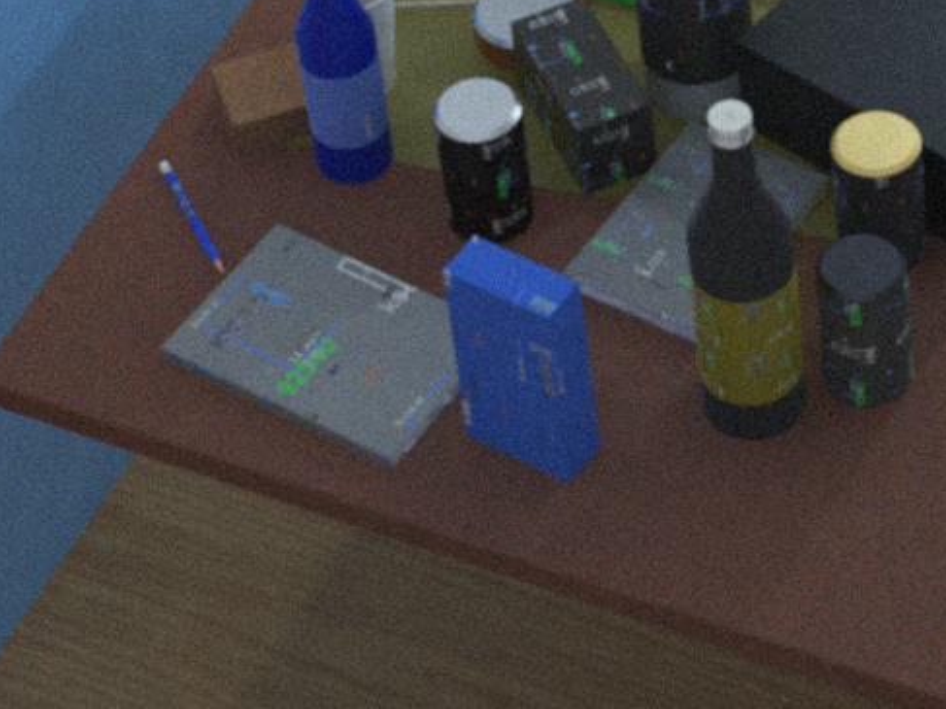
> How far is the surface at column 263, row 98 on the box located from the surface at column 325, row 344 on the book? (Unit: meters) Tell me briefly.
I get 0.25m.
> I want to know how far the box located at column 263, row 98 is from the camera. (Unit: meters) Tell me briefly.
Maybe 3.94m.
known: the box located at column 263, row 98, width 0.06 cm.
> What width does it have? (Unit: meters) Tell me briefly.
That 0.06 cm doesn't fit this picture. I'd estimate 0.06m.
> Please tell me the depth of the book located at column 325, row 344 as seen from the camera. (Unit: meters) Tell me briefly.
It's about 3.78m away.
